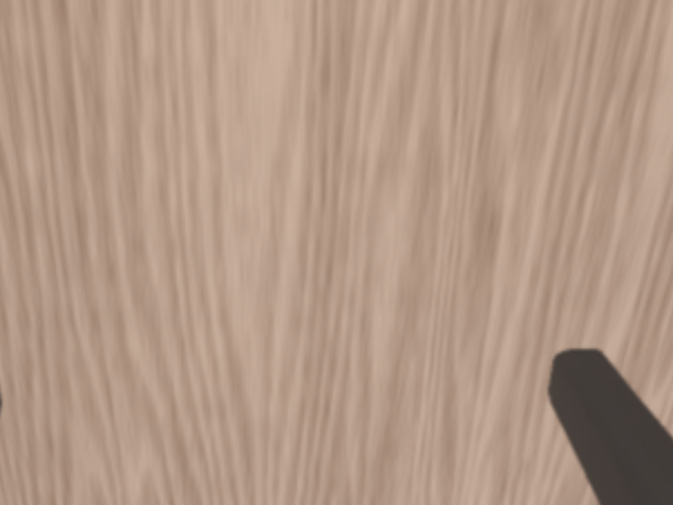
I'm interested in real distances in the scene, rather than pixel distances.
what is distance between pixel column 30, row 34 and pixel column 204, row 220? ~6.5cm.
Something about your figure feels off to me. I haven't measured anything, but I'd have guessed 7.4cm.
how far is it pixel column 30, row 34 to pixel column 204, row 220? ~6.5cm.
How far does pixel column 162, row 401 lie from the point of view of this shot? ~26.1cm.
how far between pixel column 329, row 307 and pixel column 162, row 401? ~6.2cm.
